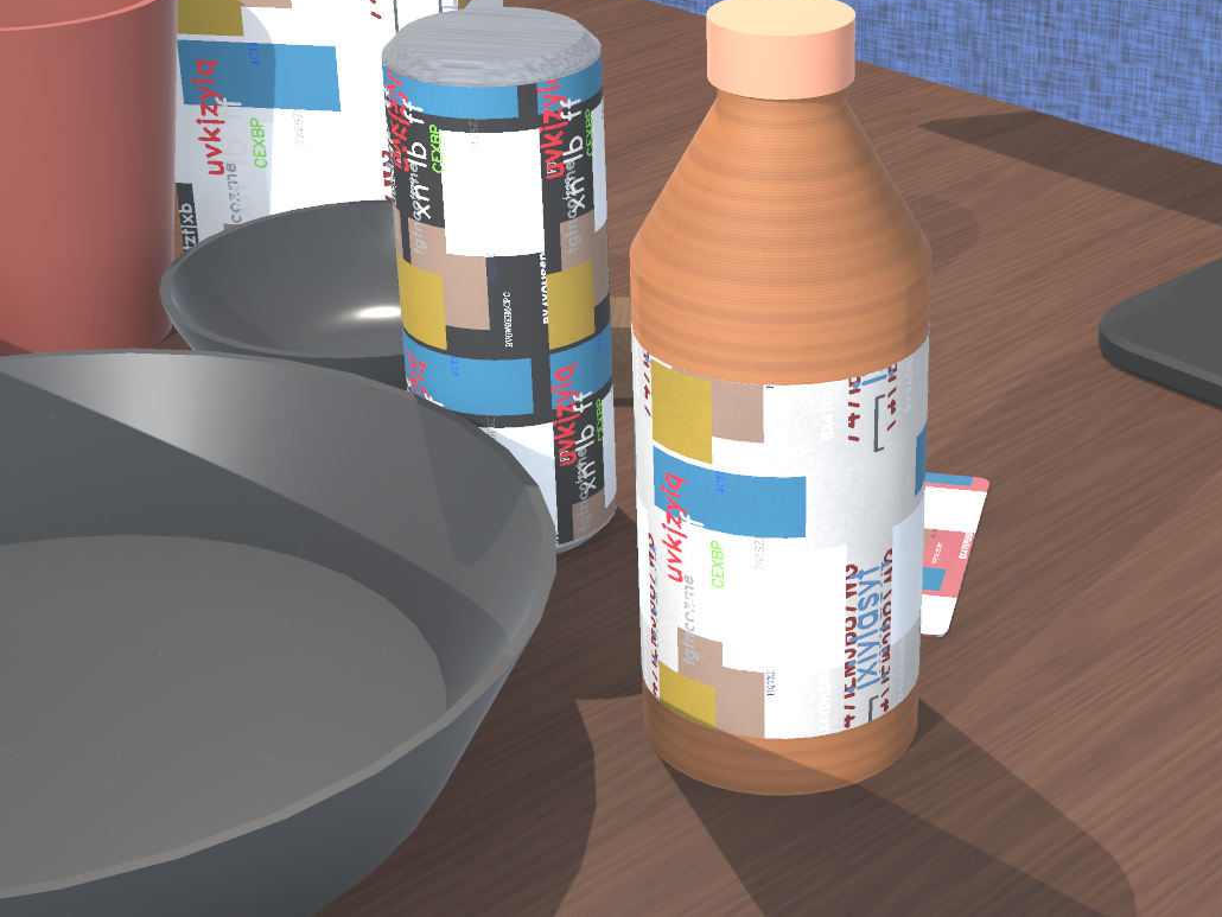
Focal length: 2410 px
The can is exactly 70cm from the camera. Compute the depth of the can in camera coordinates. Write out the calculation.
Depth ≈ 70.0 cm (as stated)
So the depth is 70.0 cm.
